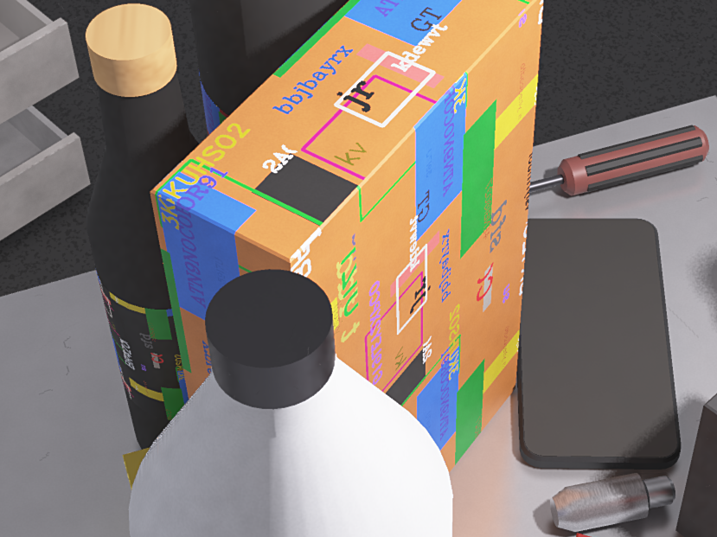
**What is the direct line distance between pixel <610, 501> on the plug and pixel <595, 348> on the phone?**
about 9.1 cm

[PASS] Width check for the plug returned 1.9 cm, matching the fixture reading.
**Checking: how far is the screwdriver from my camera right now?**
about 81.7 cm

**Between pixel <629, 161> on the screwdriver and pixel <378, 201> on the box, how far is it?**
about 31.7 cm

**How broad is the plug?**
1.9 cm

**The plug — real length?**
about 5.4 cm

